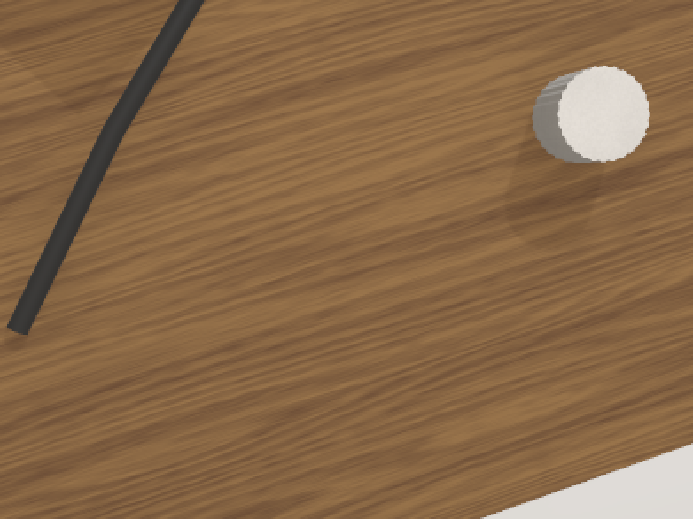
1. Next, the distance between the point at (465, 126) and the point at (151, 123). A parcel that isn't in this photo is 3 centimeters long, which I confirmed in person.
Roughly 9.2 centimeters.
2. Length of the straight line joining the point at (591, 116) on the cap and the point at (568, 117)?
Roughly 0.7 centimeters.
